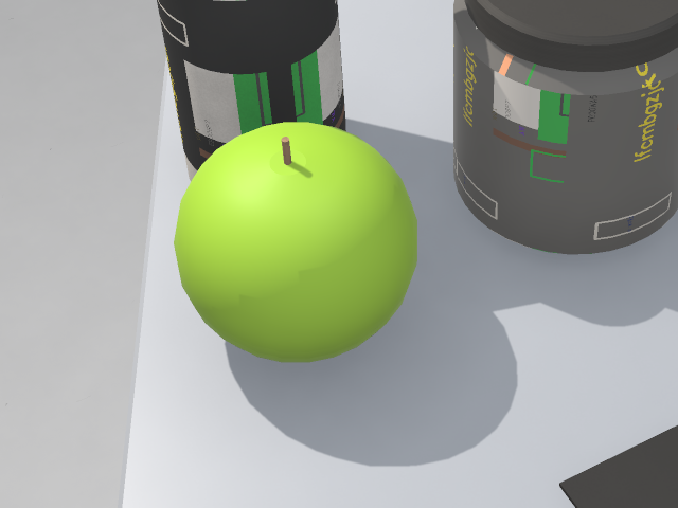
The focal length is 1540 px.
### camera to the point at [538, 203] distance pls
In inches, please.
21.1

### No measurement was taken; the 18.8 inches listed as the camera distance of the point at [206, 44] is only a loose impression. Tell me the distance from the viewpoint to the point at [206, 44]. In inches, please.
20.5

